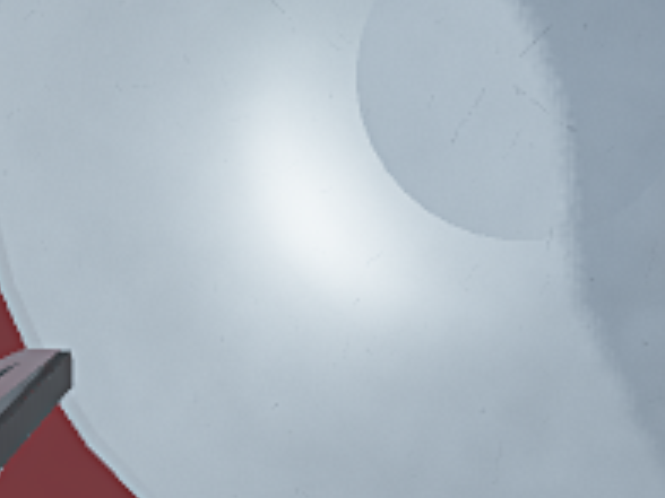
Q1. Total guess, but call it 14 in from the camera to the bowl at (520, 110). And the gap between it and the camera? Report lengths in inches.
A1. It's roughly 11.8 in from the lens.

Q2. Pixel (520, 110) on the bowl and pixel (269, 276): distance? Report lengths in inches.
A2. roughly 2.7 in

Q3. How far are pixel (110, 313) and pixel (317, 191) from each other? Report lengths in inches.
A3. About 2.4 in.

